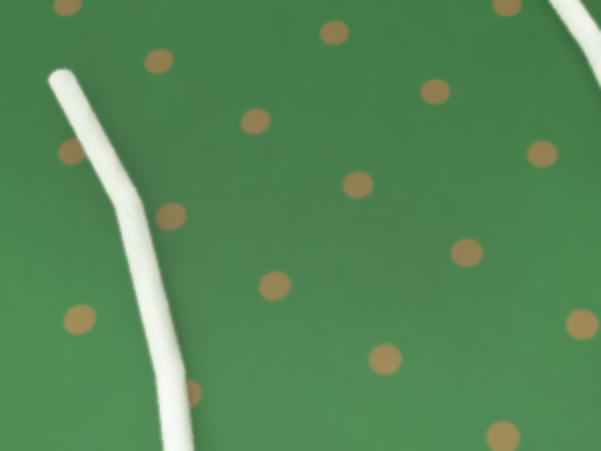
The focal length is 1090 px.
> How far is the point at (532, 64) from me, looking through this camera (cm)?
20.8 cm
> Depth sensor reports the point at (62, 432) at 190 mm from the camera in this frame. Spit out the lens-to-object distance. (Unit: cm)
19 cm
